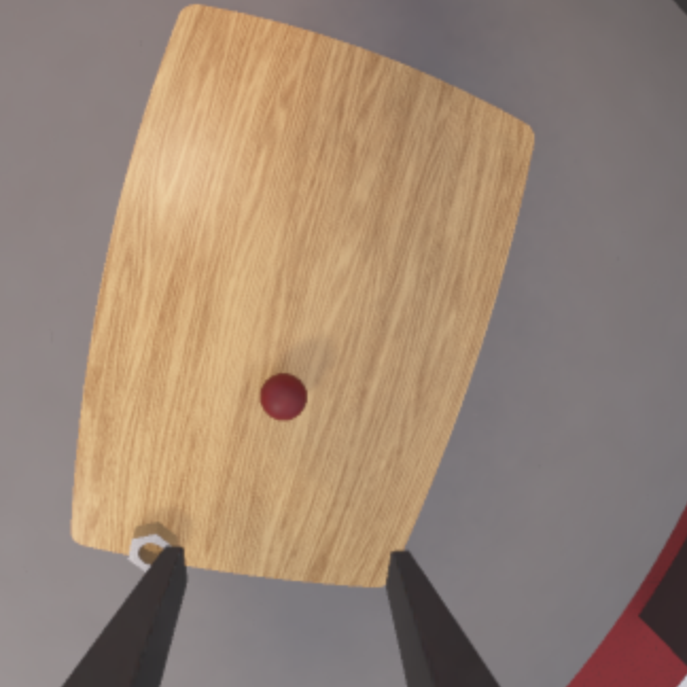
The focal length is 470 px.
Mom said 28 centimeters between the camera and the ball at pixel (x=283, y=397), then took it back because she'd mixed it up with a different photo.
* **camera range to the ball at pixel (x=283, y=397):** 32.7 centimeters
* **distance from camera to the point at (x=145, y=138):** 29.9 centimeters
